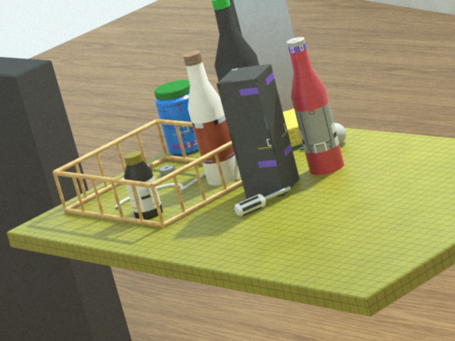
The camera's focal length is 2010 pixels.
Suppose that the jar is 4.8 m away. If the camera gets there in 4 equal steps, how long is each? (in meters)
1.2 m
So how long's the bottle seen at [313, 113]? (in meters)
0.3 m
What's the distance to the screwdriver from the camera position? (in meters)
4.3 m
